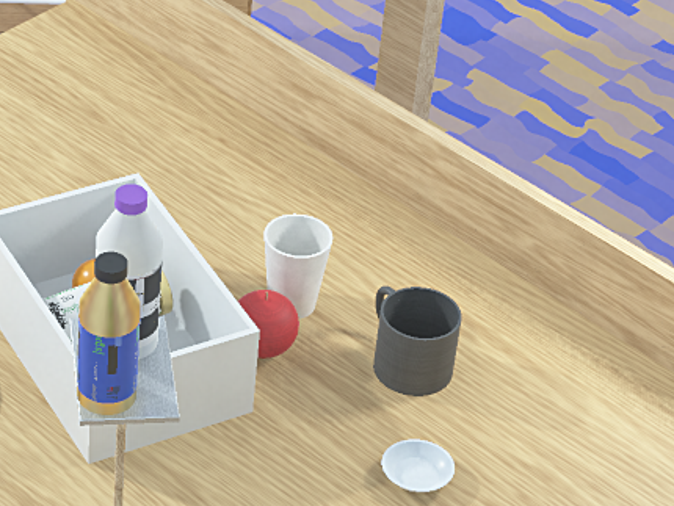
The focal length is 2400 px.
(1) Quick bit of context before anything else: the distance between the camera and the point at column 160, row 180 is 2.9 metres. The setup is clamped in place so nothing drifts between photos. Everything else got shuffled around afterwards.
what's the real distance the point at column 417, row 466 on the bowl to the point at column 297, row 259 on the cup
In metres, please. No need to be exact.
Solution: I get 0.3 metres.
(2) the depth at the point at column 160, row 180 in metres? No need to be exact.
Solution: The depth is 2.9 metres.
